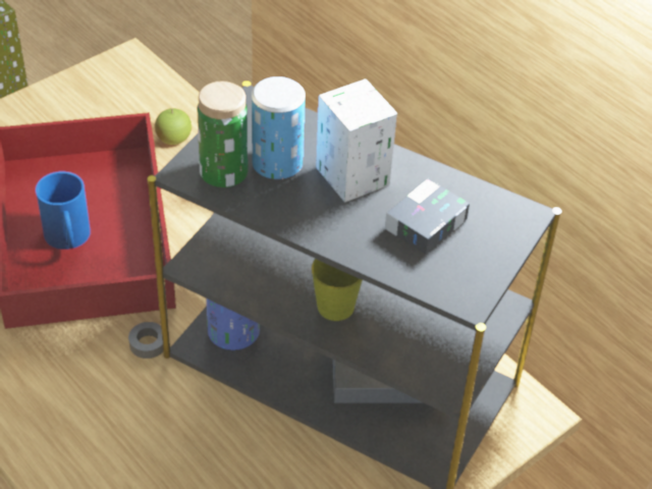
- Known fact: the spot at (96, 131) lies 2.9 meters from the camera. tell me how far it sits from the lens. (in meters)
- 2.9 meters
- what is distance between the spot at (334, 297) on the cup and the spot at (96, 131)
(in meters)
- 0.92 meters
